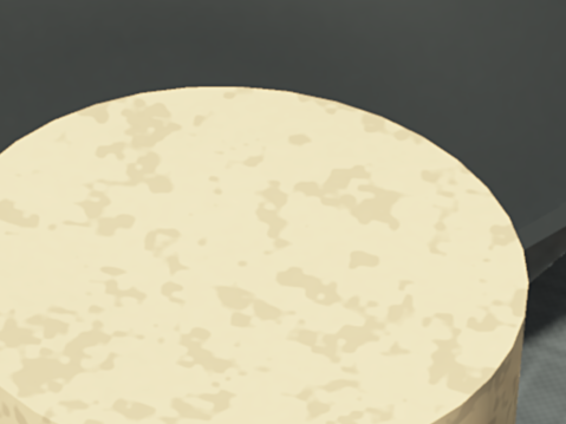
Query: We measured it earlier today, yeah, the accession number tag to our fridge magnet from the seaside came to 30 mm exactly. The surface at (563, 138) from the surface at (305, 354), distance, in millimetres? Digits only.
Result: 476
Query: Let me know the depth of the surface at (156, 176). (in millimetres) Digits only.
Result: 332
